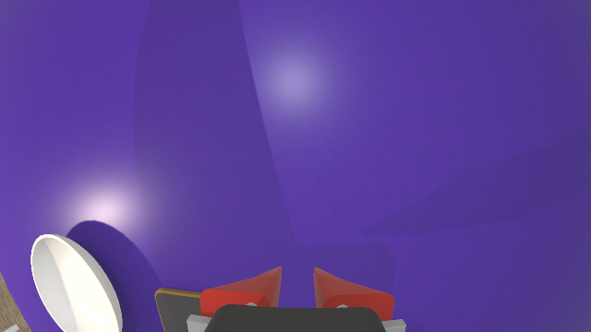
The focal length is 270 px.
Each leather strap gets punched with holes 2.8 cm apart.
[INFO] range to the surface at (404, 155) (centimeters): 19
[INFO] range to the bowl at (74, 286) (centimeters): 21
